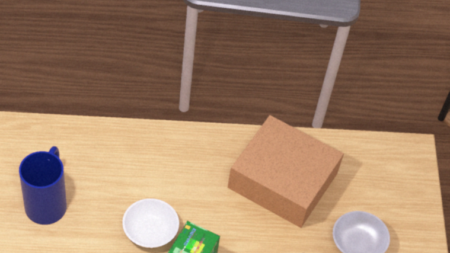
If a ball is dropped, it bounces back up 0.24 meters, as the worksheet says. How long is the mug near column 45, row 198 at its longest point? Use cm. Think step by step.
Distance ≈ 164.4 cm
Edges: (38, 151), (49, 224)
Size in pixels = √((49 − 38)² + (224 − 151)²) = 74 px
Focal length ≈ 1020 px
Physical size = distance × size in pixels ÷ focal length = 164.4 × 74 ÷ 1020 = 11.9 cm
